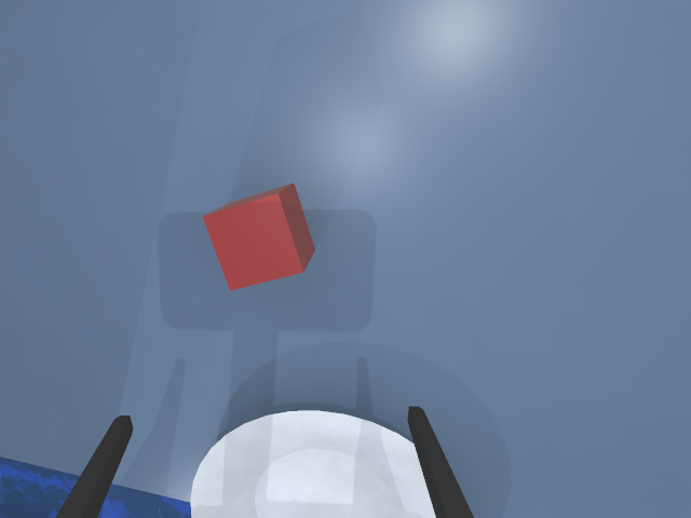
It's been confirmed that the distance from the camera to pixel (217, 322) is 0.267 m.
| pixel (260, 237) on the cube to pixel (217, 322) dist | 0.088 m |
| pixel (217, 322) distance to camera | 0.267 m |
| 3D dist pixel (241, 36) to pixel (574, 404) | 0.274 m |
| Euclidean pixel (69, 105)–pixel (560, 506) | 0.383 m |
